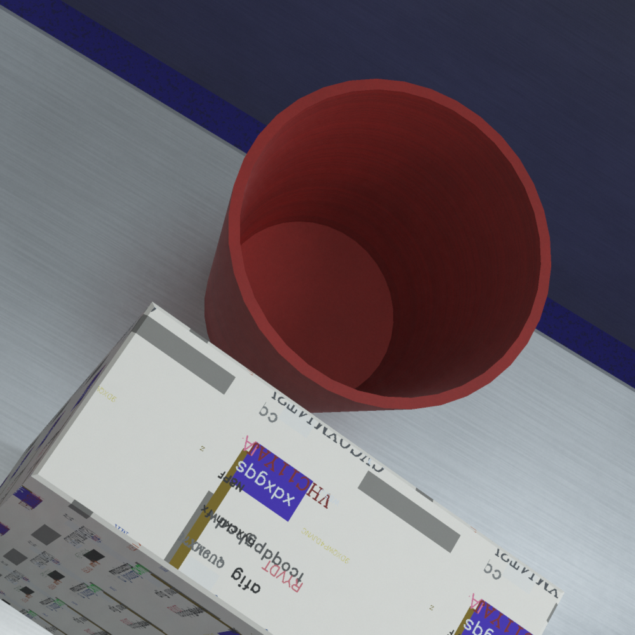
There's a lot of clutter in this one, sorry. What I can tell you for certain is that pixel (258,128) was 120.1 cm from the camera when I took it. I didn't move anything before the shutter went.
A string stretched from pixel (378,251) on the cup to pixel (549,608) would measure 21.5 cm.
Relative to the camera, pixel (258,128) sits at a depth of 120.1 cm.
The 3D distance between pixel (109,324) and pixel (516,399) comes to 13.1 cm.
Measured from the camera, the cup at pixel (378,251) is 50.2 cm away.
